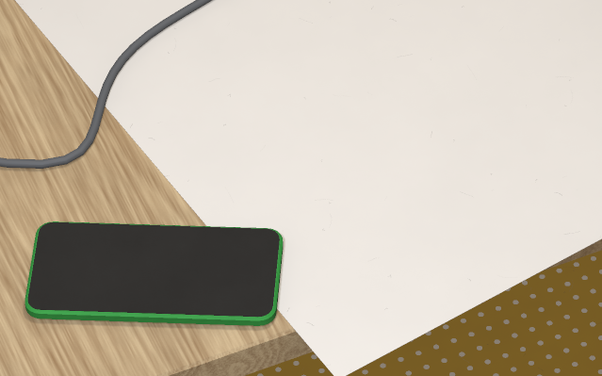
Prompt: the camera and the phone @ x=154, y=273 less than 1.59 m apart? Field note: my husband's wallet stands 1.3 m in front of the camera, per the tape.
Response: Nope

